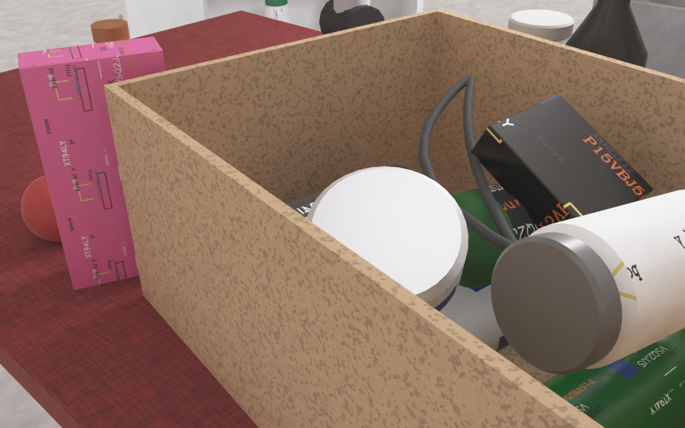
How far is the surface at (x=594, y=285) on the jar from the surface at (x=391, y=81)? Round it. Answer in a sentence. Taking depth into account, the surface at (x=594, y=285) on the jar and the surface at (x=391, y=81) are 36 cm apart.
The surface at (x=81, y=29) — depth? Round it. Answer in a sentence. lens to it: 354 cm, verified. Relative to the camera, the surface at (x=81, y=29) sits at a depth of 354 cm.
